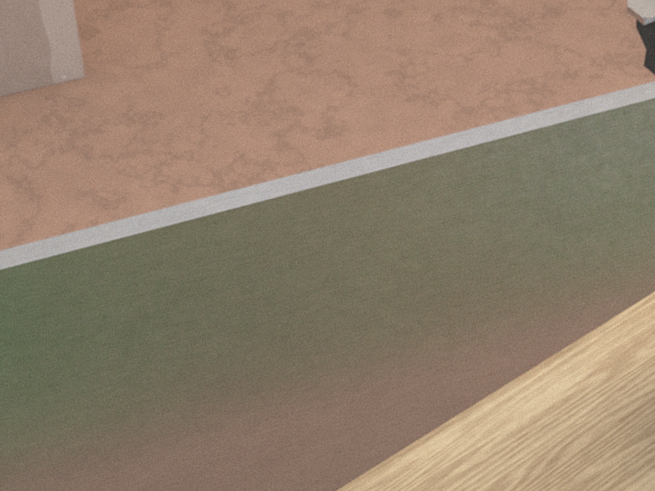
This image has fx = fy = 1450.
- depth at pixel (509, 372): 1.23 meters
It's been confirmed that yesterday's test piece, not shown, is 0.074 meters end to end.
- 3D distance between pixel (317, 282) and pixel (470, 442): 0.28 meters
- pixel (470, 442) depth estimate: 0.83 meters
